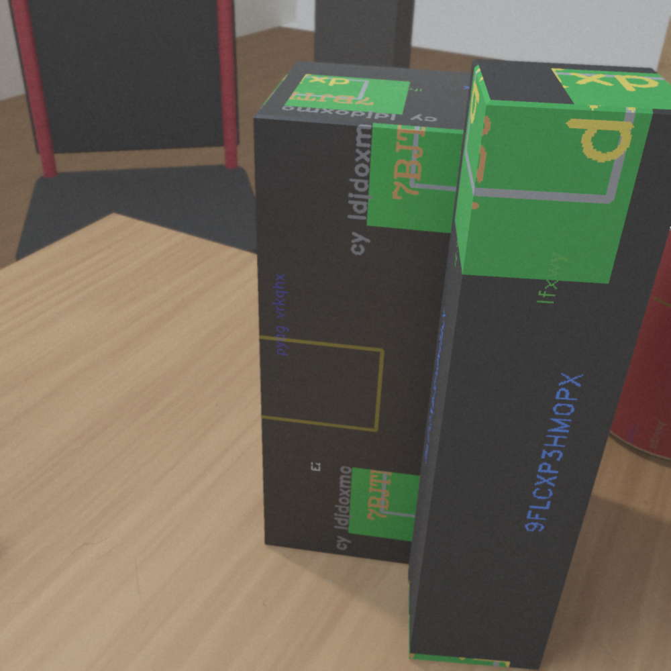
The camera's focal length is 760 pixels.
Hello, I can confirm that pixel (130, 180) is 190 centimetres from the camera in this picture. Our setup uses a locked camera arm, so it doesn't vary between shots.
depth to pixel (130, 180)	190 centimetres
